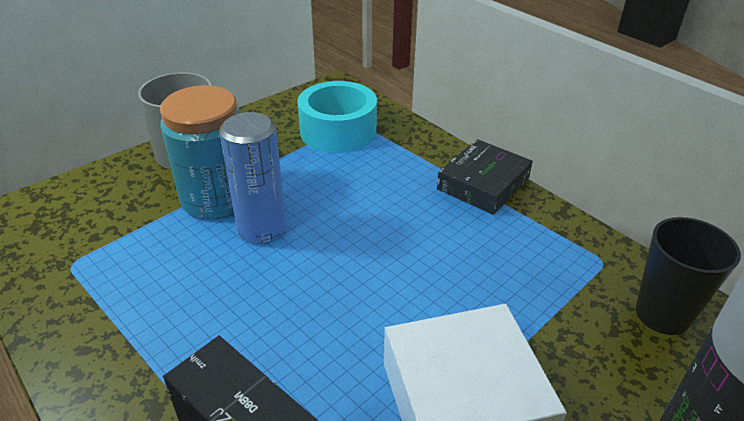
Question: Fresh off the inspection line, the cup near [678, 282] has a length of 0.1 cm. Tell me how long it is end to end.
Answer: Roughly 0.105 m. The 0.1 cm figure must have the wrong number or unit.

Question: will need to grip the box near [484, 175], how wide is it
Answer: 0.082 m

